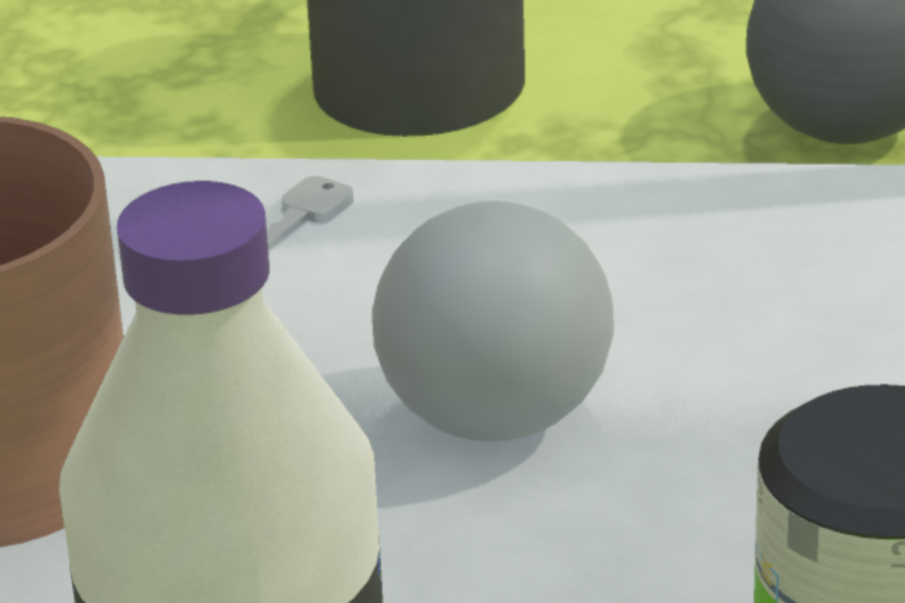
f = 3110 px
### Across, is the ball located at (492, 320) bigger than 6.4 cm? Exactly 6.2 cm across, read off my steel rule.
no

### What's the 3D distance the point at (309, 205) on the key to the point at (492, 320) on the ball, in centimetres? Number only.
15.3

